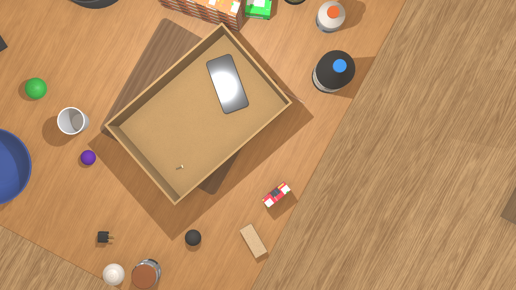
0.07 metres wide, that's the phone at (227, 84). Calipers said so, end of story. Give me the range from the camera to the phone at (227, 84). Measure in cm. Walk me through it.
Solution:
Real size = 7.0 cm (your figure)
Opposite edges: (214, 88), (240, 79)
Size in pixels = sqrt((240 - 214)**2 + (88 - 79)**2) = 28 px
Focal length ~ 840 px
Distance from the camera = focal length * real size / size in pixels = 840 * 7.0 / 28 = 210.0 cm
